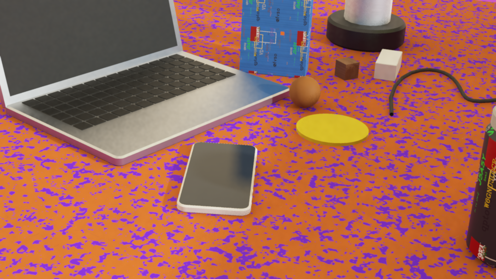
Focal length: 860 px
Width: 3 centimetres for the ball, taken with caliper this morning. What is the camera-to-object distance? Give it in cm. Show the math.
Physical size ≈ 3.0 cm (given)
Endpoints: (289, 91), (320, 91)
Size in pixels = 320 - 289 = 31 px
Depth = focal length × physical size / size in pixels = 860 × 3.0 / 31 = 83.2 cm
